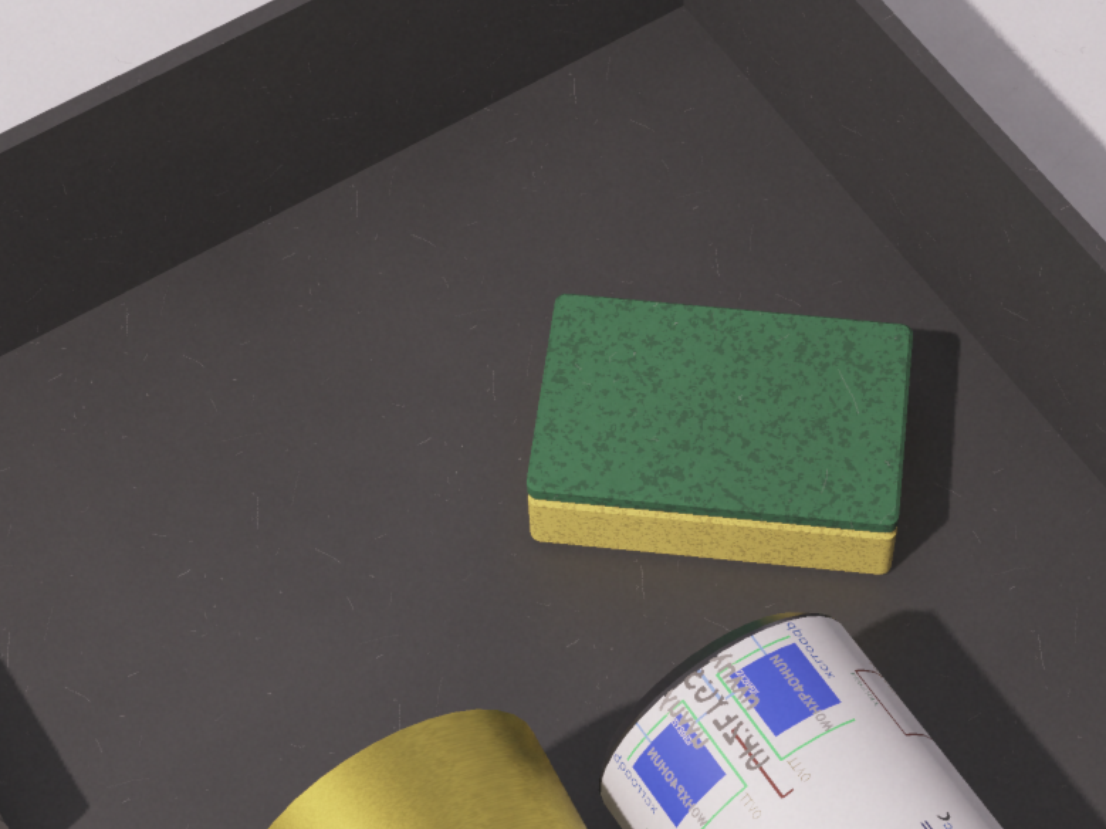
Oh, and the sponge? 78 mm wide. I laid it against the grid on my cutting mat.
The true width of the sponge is 78 mm.
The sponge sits 808 mm from the camera.
